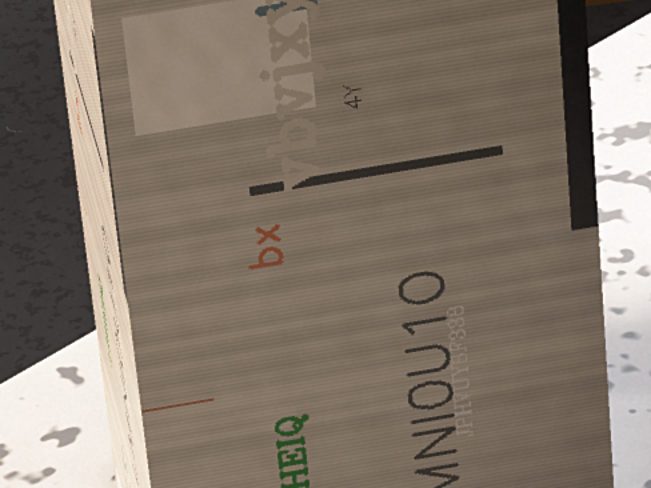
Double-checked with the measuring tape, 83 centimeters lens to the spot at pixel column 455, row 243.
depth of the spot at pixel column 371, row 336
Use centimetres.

83.7

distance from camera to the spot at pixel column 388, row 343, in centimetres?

83.8

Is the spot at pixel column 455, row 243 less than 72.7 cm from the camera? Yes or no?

No

